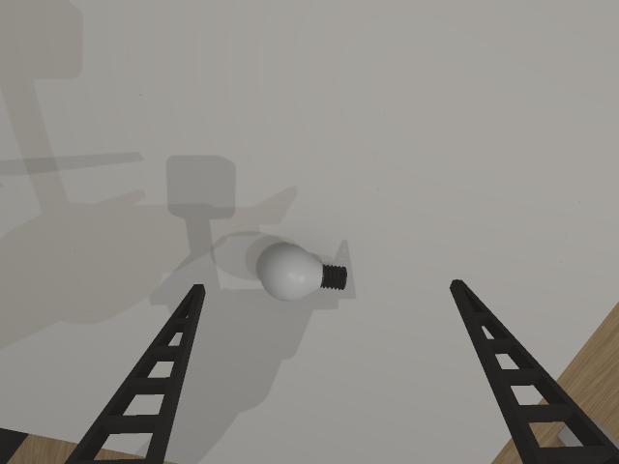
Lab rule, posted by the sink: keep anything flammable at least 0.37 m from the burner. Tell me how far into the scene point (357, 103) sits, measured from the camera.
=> ~0.224 m.
